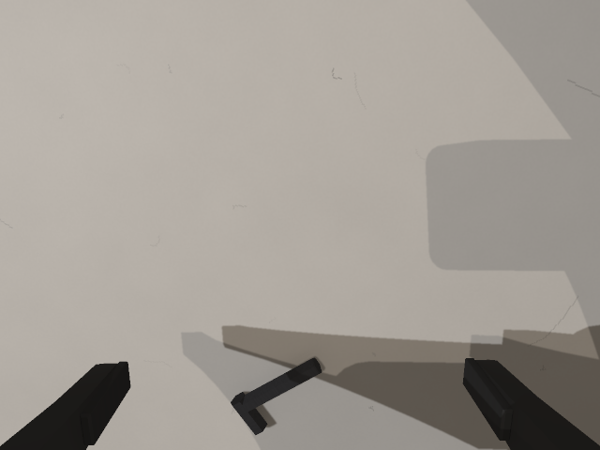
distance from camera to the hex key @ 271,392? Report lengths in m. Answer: 0.142 m
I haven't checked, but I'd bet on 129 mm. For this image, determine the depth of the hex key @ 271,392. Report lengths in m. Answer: 0.142 m
